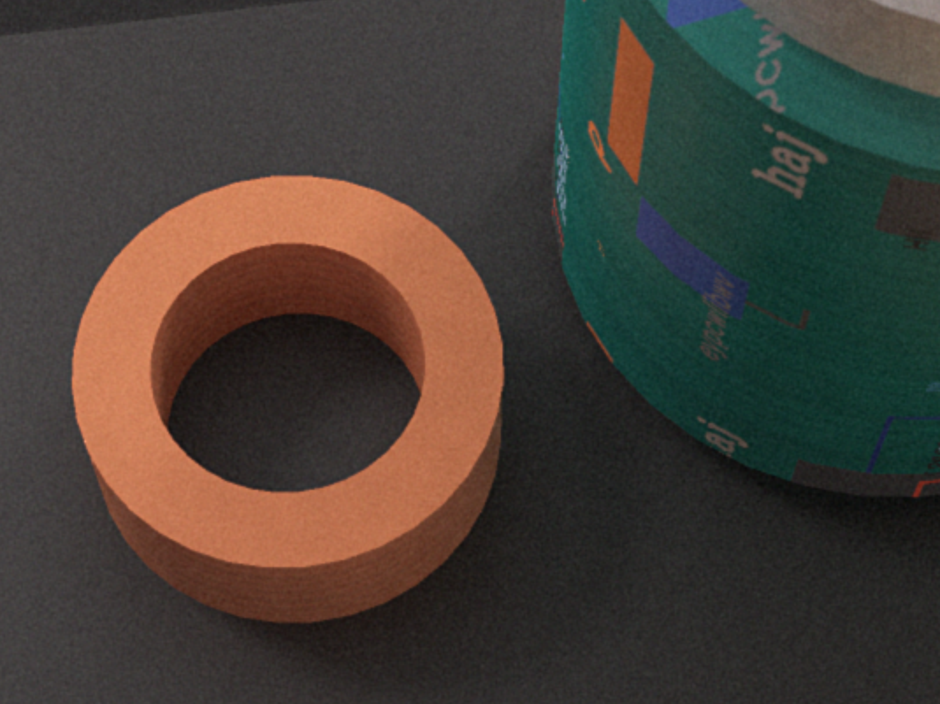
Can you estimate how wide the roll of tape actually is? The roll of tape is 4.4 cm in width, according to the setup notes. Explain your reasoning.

Real span ≈ 4.4 cm (as stated)
There's nothing to calculate: the width is 4.4 cm.
